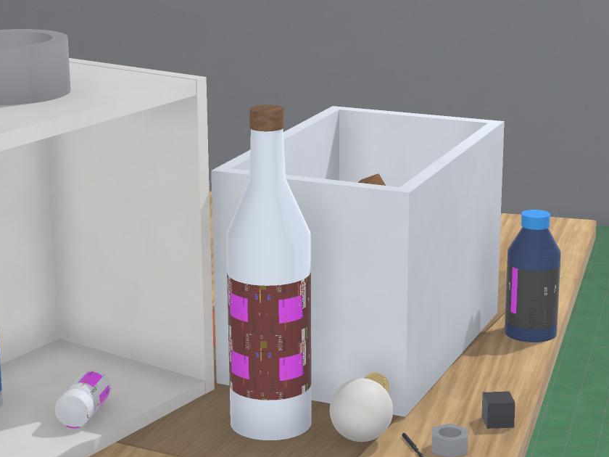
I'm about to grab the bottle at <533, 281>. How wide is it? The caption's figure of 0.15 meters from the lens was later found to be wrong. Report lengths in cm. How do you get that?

Distance ≈ 154.7 cm
Edge pixels: (507, 274), (559, 277)
Apparent size = sqrt((559 - 507)^2 + (277 - 274)^2) = 52 px
Focal length ≈ 1460 px
Physical size = distance * apparent size / focal length = 154.7 * 52 / 1460 = 5.5 cm
